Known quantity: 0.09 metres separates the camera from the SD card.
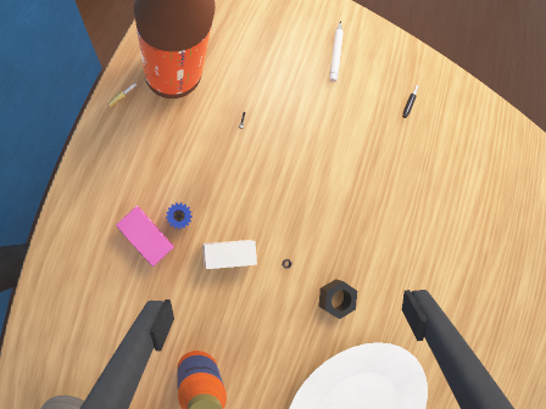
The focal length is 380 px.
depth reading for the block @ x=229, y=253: 0.37 metres
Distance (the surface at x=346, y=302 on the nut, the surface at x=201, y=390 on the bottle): 0.2 metres
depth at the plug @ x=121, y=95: 0.37 metres
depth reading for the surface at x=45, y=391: 0.34 metres
